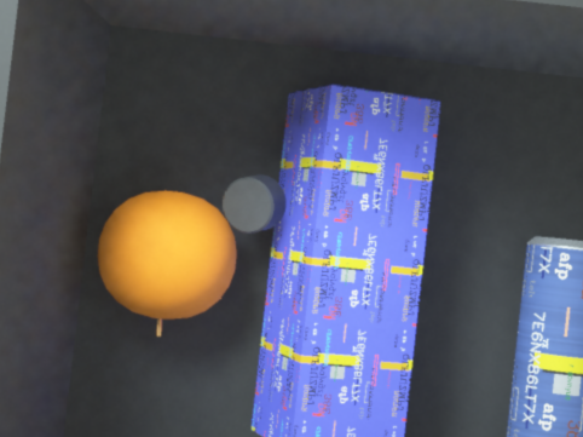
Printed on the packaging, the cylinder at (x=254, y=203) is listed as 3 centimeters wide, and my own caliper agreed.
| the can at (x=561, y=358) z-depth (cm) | 63 |
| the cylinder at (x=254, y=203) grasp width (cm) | 3 |
